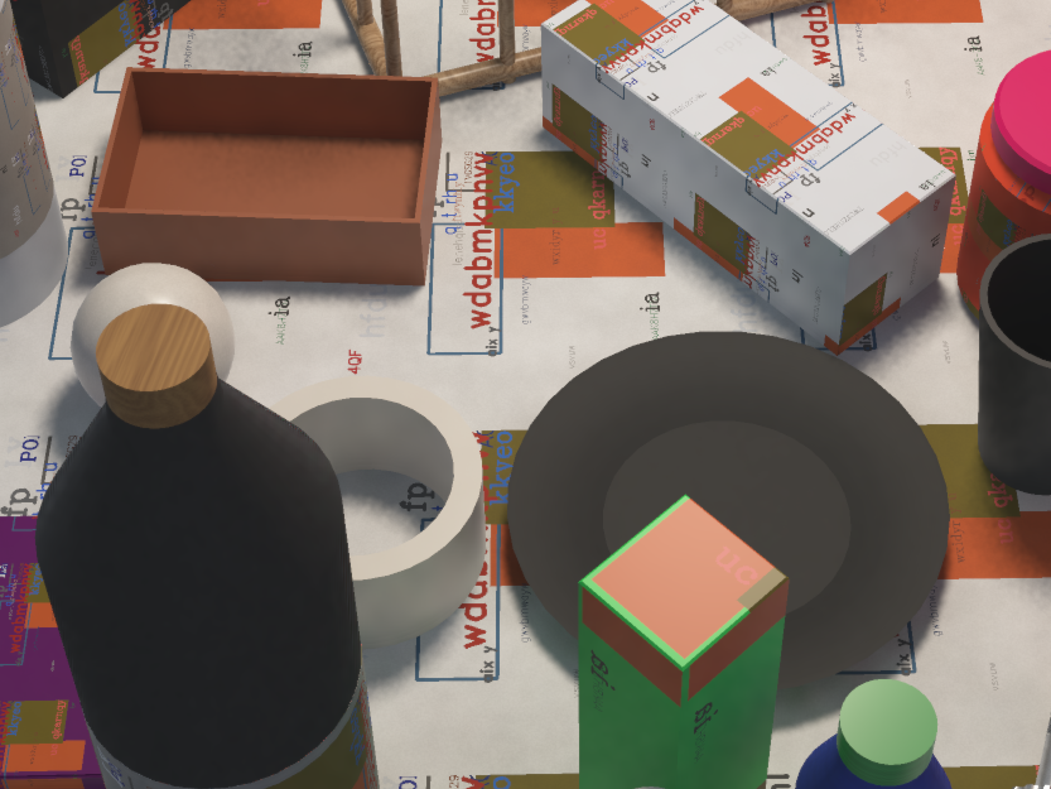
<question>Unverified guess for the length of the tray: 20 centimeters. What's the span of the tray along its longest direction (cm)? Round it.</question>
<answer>15 centimeters</answer>
